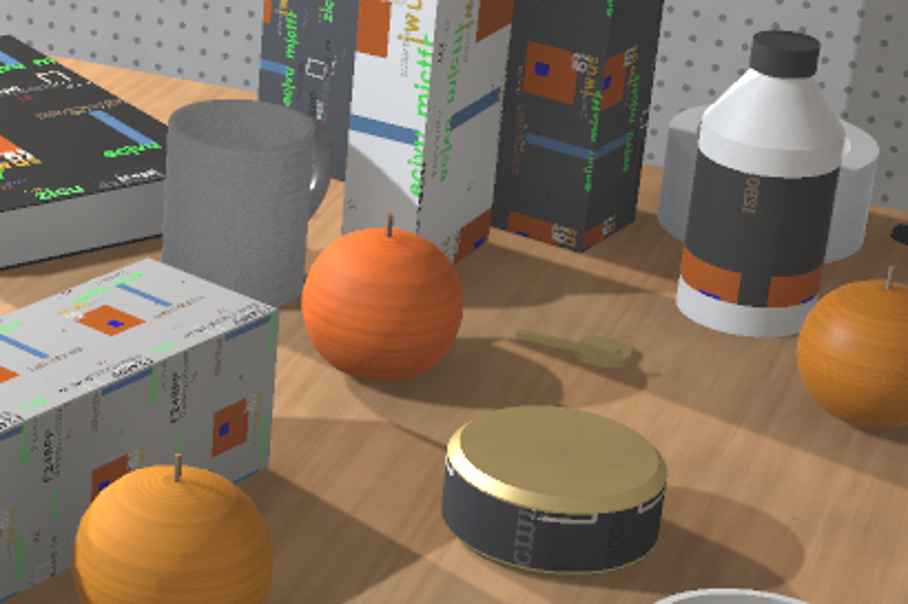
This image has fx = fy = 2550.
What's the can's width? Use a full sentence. In reality, the can is 3.3 inches wide.
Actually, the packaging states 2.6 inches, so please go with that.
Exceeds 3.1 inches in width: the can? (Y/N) N.
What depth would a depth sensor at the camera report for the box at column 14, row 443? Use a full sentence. The box at column 14, row 443 has a depth from the camera of 28.8 inches.
